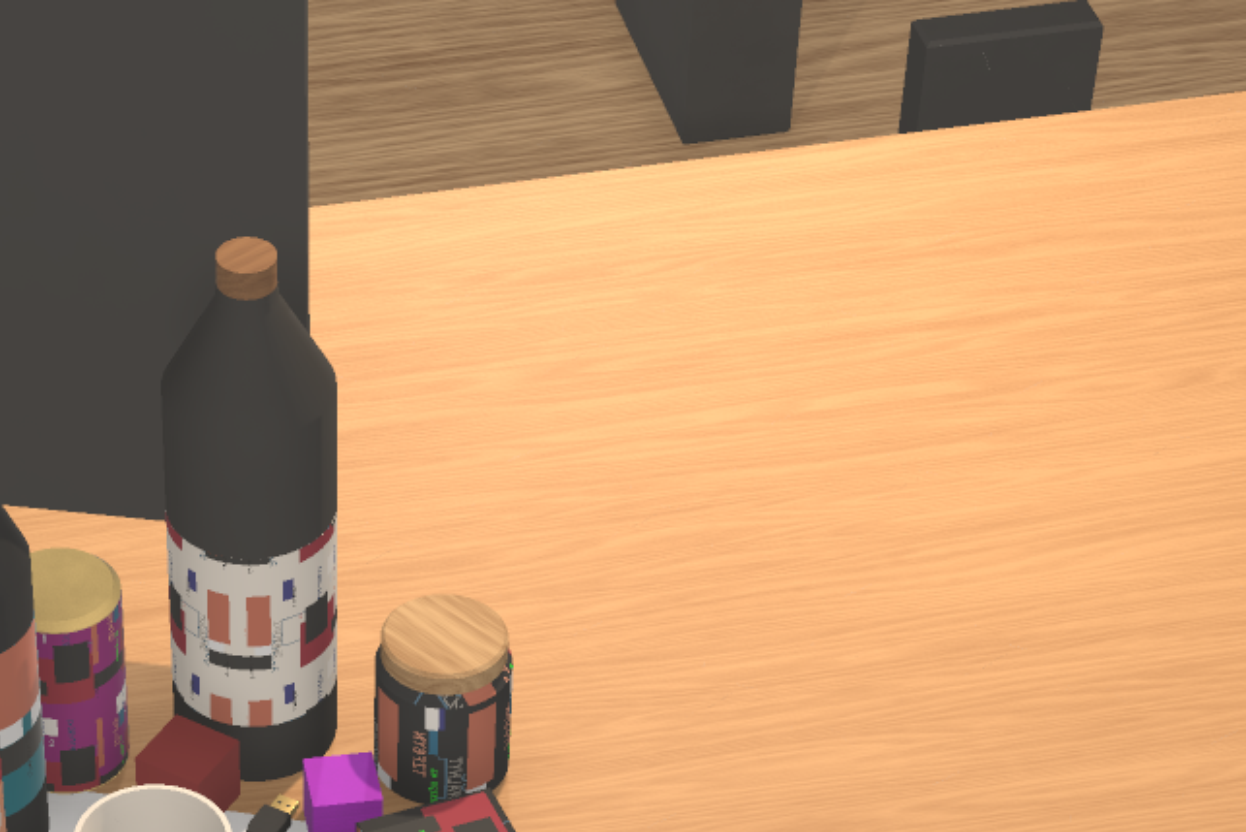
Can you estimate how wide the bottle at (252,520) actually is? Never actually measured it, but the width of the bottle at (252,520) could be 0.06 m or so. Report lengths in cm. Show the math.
Distance from the camera: about 195.4 cm
Edge pixels: (165, 509), (336, 509)
Size in pixels = 336 - 165 = 171 px
Focal length: about 3870 px
Physical size = distance from the camera * size in pixels / focal length = 195.4 * 171 / 3870 = 8.6 cm
